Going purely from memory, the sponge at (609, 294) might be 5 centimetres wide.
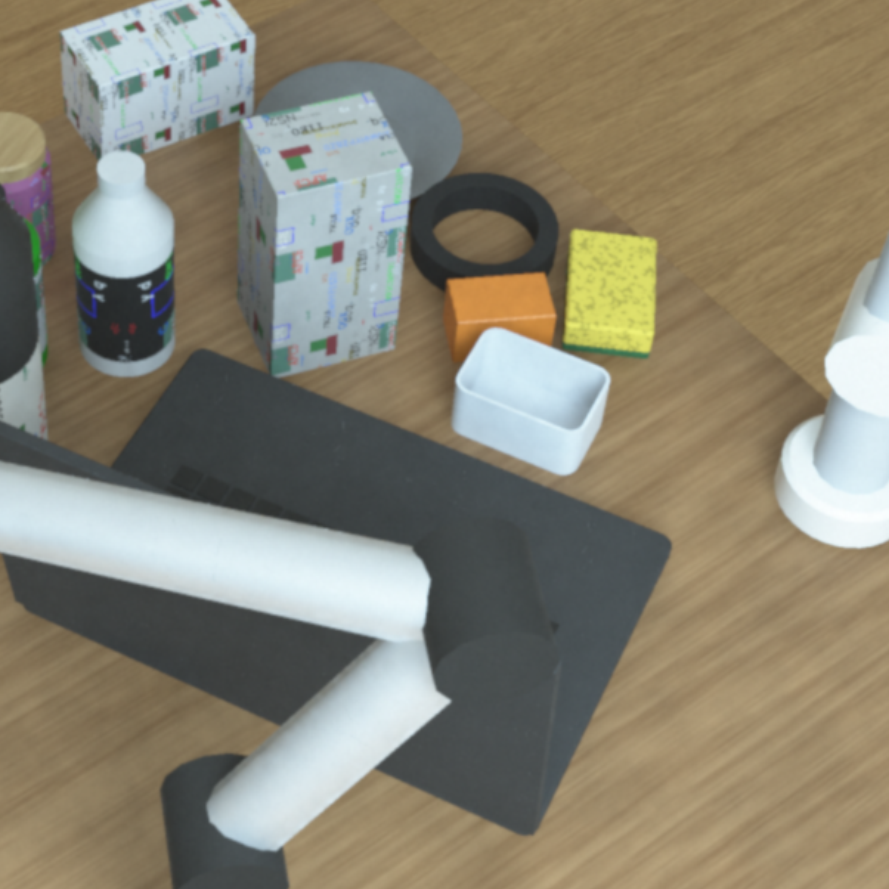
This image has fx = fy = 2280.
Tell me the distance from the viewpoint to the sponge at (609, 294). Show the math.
True size ≈ 6.1 cm
Edge pixels: (566, 291), (654, 297)
Apparent size = √((654 - 566)² + (297 - 291)²) = 88 px
Distance from the camera = focal length × true size / apparent size = 2280 × 6.1 / 88 = 158.0 cm
